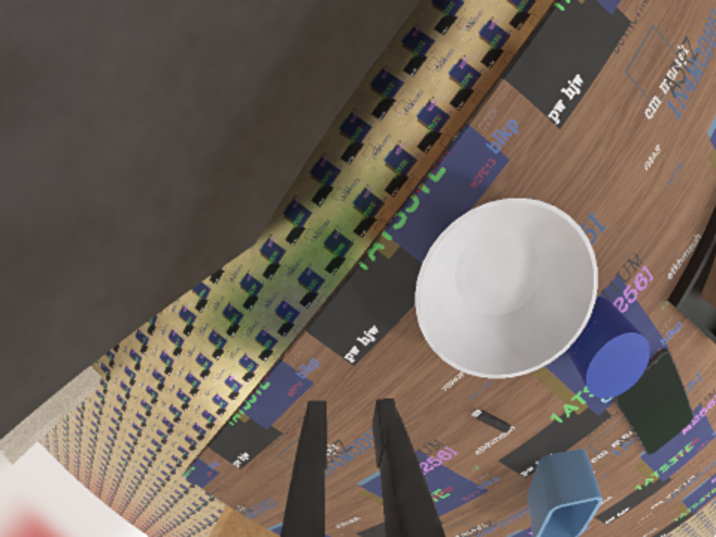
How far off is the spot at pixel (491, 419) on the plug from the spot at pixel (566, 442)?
About 4.2 inches, straight-line.
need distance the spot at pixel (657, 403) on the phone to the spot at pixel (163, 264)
approx 28.5 inches
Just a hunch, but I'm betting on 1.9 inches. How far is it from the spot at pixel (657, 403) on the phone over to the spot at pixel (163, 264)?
About 28.5 inches apart.
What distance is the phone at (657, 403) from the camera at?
It's 10.1 inches away.
